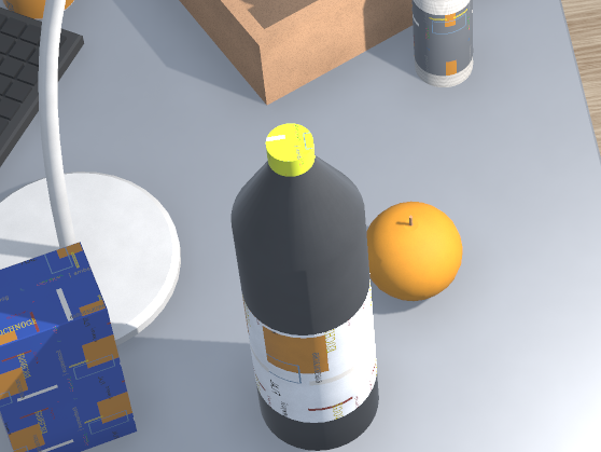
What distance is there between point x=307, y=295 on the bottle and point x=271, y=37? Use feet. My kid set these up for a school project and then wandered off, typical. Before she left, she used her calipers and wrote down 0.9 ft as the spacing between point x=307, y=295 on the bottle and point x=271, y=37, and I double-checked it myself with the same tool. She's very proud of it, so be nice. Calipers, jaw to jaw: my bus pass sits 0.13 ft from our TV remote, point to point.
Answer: 0.9 ft
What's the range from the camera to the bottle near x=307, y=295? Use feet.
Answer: approximately 3.9 ft
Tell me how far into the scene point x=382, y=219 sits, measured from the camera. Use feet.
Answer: approximately 4.4 ft
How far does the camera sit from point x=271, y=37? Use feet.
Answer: approximately 4.7 ft
